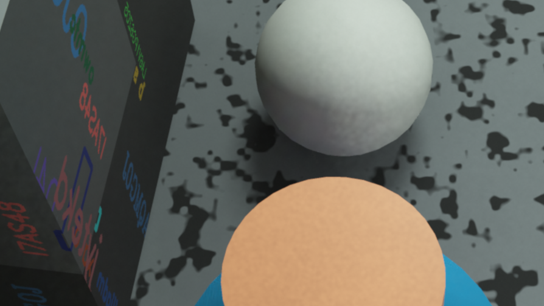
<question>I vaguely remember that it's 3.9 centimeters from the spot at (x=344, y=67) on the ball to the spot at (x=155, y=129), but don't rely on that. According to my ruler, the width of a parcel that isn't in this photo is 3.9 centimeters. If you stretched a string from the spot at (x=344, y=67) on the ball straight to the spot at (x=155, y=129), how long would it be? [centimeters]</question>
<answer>5.3</answer>
